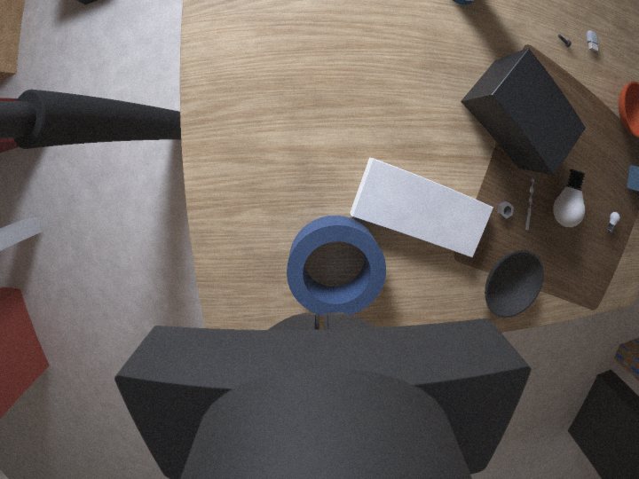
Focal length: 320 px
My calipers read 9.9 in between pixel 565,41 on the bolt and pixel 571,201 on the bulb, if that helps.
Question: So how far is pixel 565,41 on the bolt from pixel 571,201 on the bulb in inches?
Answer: 9.9 in.

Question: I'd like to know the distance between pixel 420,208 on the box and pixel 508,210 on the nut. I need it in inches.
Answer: 5.8 in.

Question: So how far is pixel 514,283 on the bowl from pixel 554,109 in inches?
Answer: 10.6 in.

